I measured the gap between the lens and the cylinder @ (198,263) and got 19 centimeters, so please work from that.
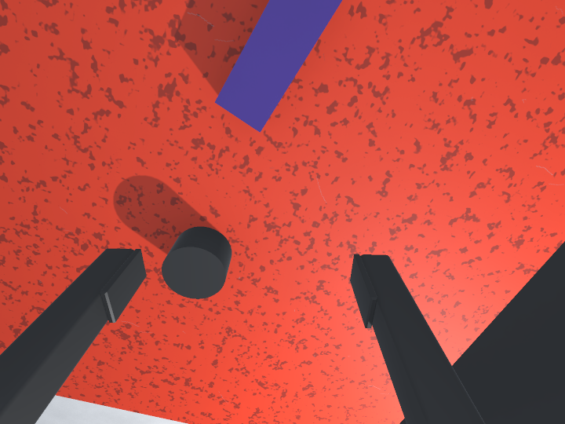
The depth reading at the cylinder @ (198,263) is 19 centimeters.
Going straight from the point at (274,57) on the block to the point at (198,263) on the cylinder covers 12.8 centimeters.
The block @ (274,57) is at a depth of 14.8 centimeters.
